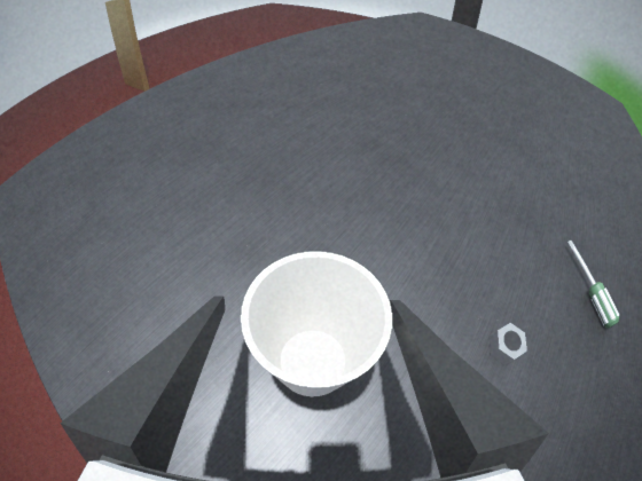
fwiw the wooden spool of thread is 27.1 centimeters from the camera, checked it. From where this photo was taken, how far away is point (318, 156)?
About 33.7 centimeters
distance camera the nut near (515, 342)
About 20.1 centimeters
